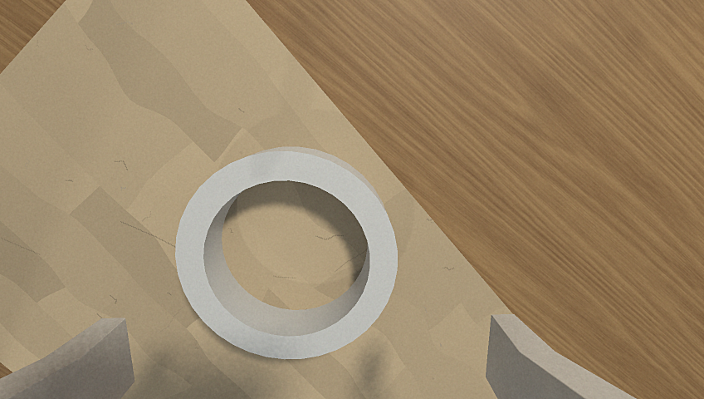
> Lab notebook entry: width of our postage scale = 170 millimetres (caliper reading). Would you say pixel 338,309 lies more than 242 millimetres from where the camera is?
No
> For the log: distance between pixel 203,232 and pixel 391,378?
Roughly 133 millimetres in a straight line.
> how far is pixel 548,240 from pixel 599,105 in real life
Just about 71 millimetres.
